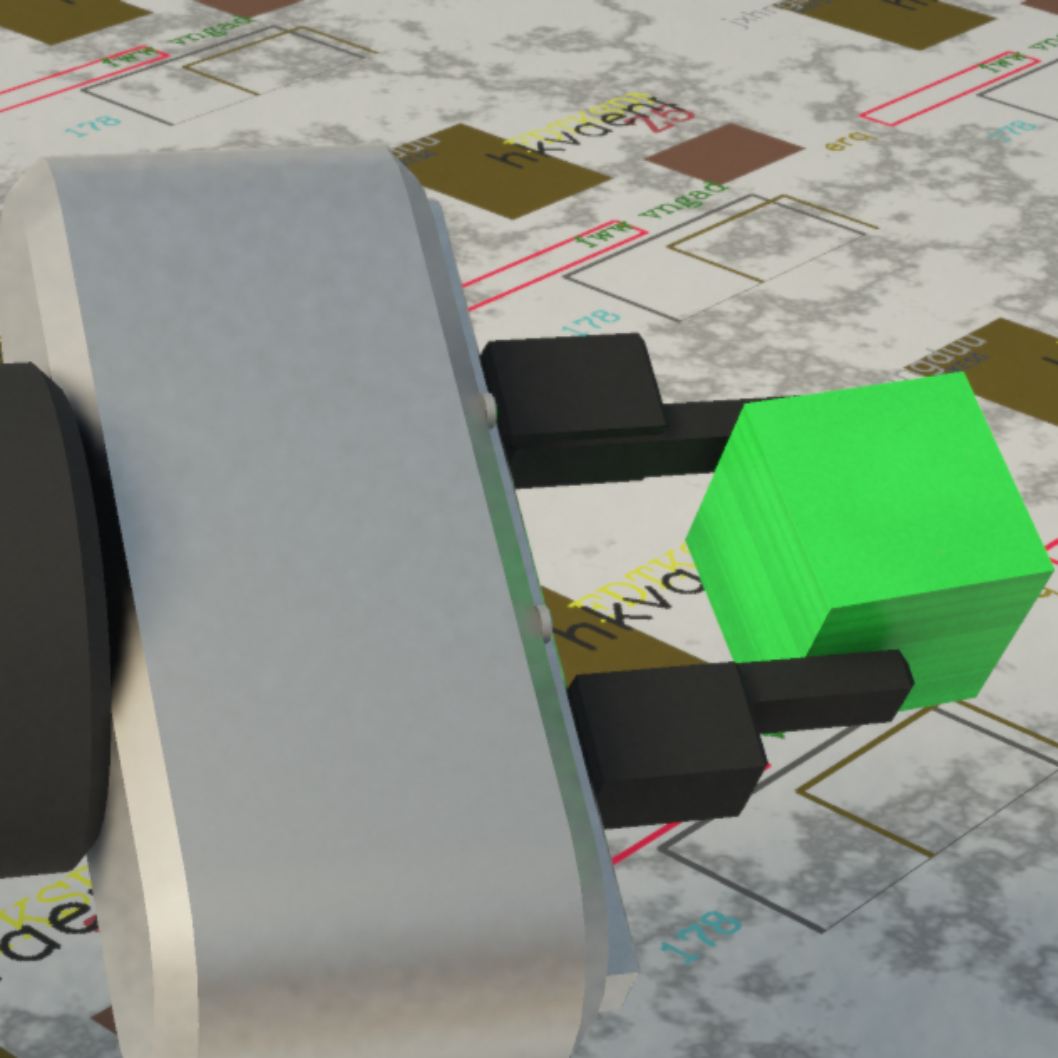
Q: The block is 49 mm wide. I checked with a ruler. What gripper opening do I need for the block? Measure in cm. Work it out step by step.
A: Actual size = 4.9 cm (as stated)
So the width is 4.9 cm.
